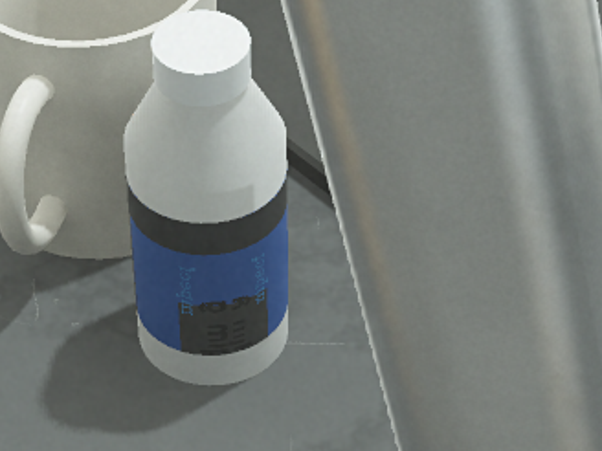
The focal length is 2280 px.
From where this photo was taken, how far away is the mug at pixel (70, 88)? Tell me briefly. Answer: 75.1 cm.
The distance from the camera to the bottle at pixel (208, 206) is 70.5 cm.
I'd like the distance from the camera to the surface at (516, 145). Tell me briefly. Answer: 42.9 cm.
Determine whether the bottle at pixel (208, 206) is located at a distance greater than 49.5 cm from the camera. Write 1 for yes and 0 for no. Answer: 1
